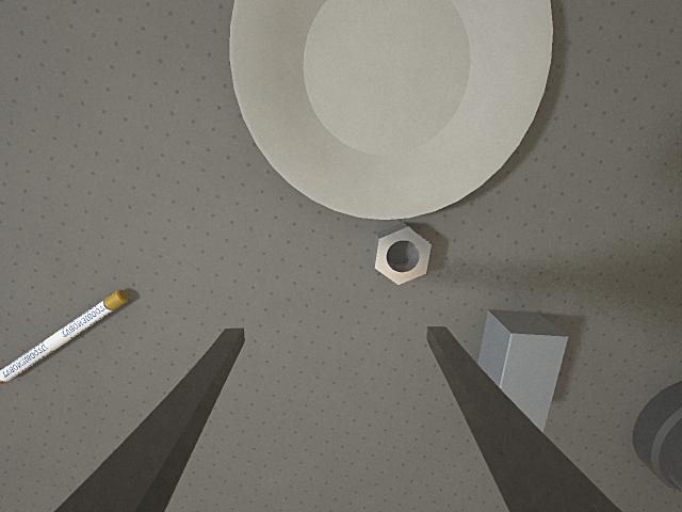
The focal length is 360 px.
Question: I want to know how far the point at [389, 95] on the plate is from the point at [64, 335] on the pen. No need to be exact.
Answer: 0.26 meters or so.

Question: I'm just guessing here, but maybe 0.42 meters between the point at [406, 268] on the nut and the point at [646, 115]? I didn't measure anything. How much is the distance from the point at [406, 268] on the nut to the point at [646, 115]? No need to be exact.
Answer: The distance is about 0.17 meters.

